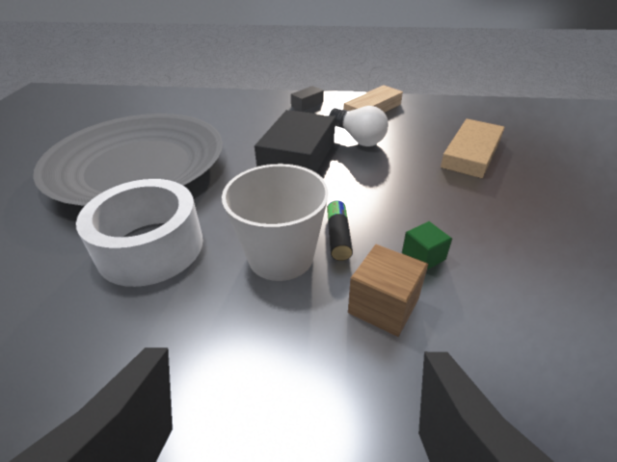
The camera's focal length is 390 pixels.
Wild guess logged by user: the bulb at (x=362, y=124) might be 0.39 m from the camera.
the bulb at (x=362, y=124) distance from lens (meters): 0.505
